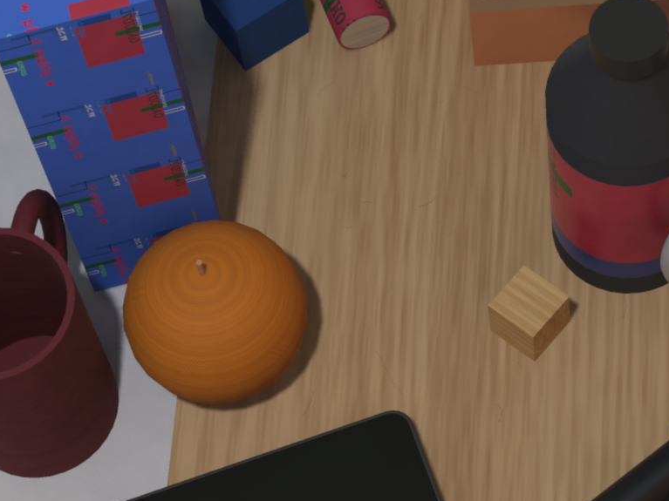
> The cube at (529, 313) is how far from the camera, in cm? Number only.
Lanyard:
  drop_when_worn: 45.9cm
106.5
